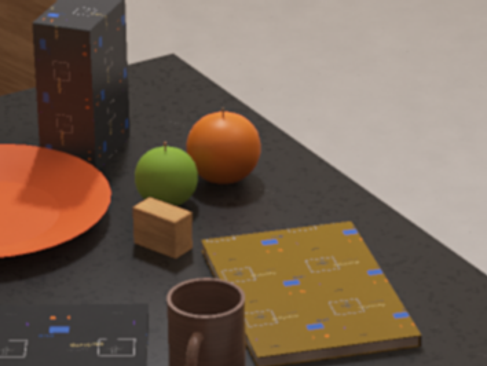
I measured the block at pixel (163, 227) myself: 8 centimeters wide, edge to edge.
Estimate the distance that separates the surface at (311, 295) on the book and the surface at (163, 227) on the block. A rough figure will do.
23 centimeters
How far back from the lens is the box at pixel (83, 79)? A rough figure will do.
286 centimeters
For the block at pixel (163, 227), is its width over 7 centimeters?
yes
